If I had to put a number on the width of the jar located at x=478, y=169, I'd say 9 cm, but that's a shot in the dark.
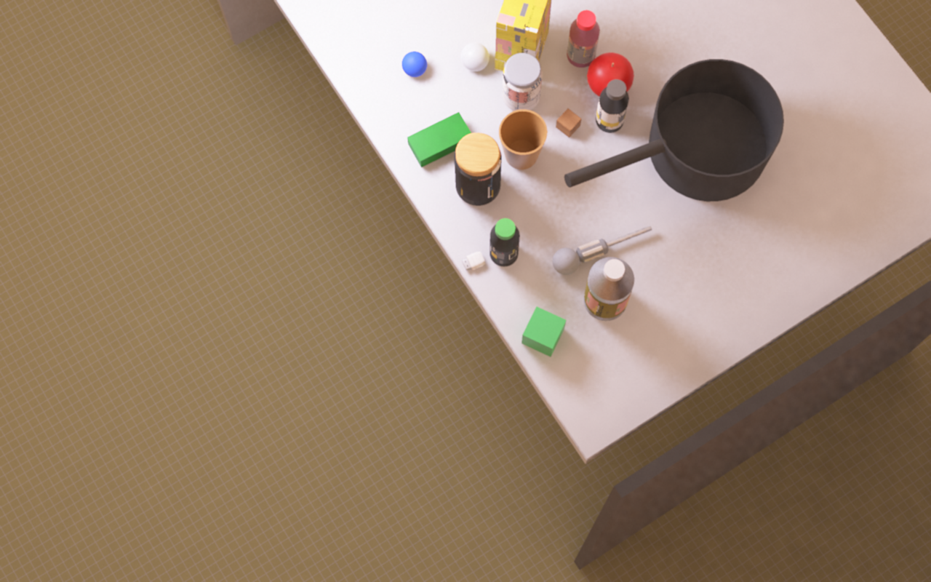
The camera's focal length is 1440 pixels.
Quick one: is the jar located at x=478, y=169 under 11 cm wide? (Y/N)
Y
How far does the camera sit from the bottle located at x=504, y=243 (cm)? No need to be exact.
220
